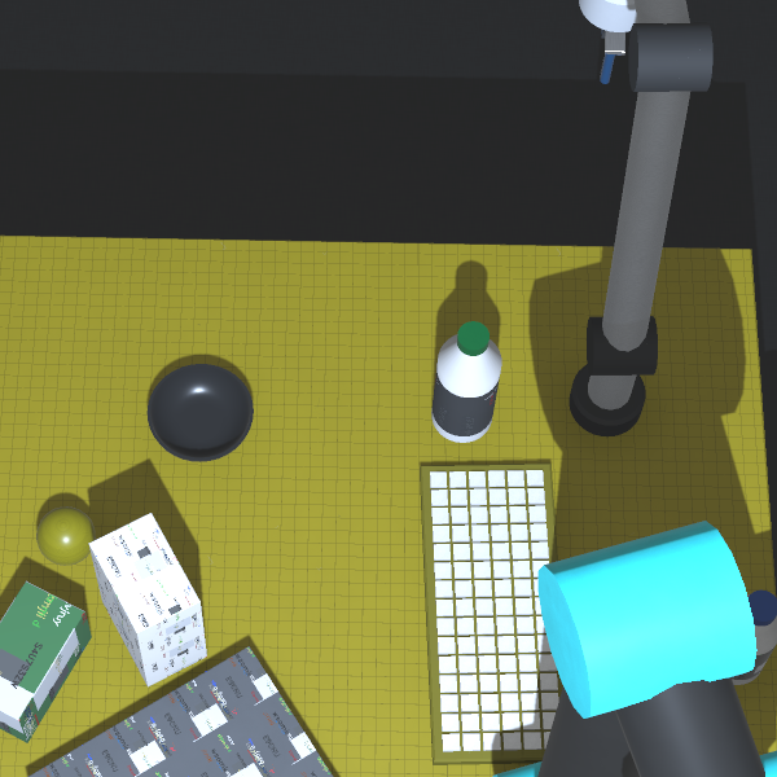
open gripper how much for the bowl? That'd be about 0.1 m.
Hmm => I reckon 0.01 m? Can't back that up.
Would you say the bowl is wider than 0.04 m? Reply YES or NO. YES.
